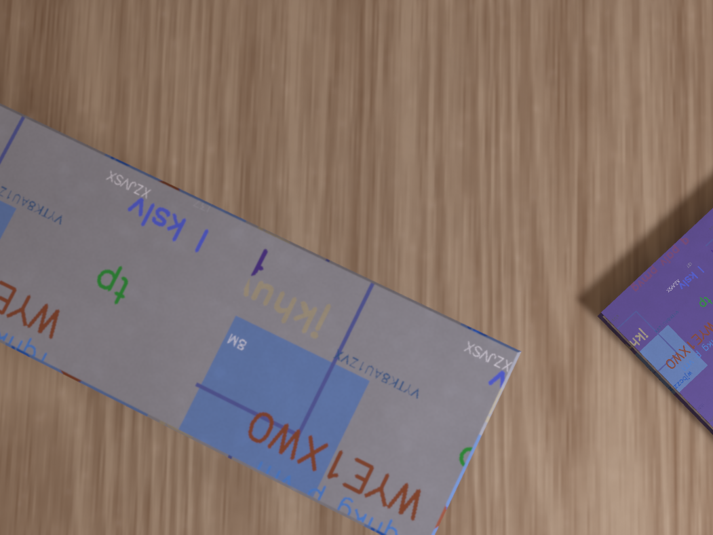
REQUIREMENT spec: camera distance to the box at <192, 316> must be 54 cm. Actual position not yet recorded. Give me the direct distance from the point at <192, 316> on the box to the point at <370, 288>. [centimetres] 5.1
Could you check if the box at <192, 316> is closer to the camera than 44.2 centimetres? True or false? True.
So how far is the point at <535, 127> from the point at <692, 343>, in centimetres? 13.6
